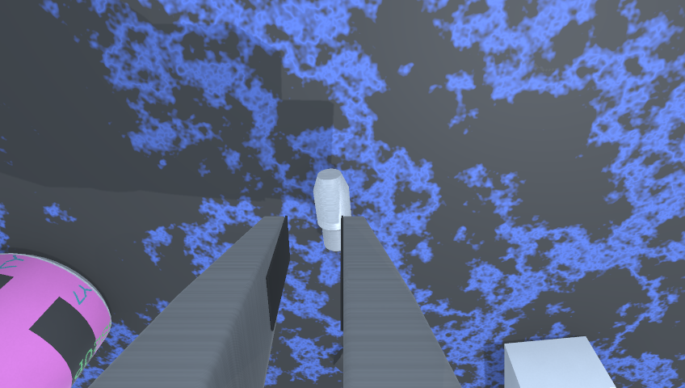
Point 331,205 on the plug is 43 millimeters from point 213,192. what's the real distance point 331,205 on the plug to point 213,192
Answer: 43 millimeters.
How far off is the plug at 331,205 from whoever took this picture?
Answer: ~115 millimeters.
